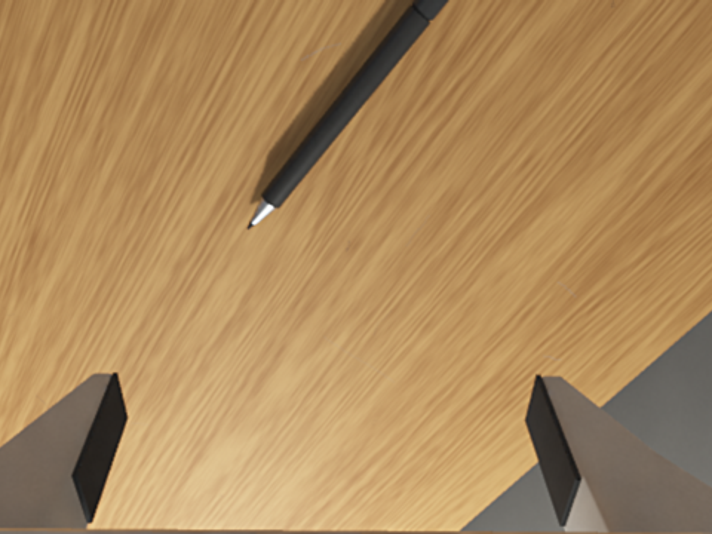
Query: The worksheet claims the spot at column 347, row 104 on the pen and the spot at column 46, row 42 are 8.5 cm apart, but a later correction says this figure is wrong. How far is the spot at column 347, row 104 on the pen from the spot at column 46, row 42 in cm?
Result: Approximately 9.5 cm.
